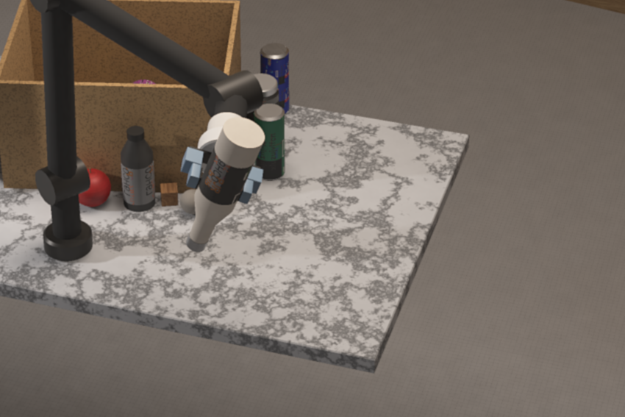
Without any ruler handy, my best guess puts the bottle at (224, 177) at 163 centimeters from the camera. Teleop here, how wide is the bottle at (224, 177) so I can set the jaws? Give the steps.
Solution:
Depth: about 258.0 cm
Endpoints: (201, 177), (239, 193)
Span in the image = sqrt((239 - 201)^2 + (193 - 177)^2) = 41 px
Focal length: about 1840 px
Physical span = depth * span in the image / focal length = 258.0 * 41 / 1840 = 5.7 cm
